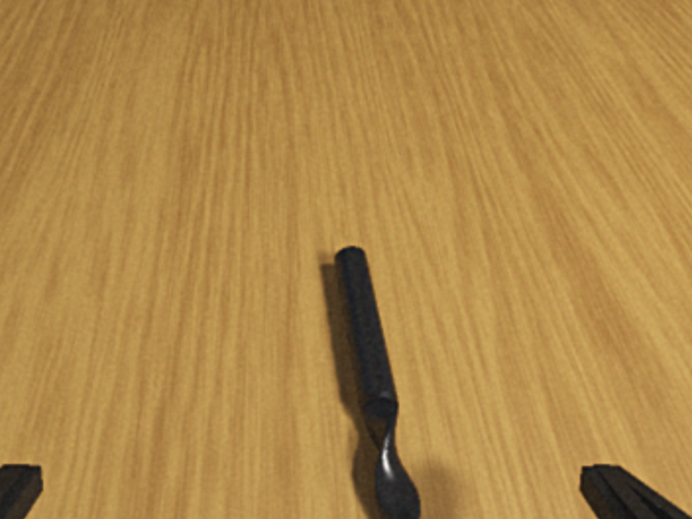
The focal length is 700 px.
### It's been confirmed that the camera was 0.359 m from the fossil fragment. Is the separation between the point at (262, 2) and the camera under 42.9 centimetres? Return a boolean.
True

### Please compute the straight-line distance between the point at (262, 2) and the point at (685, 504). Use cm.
23

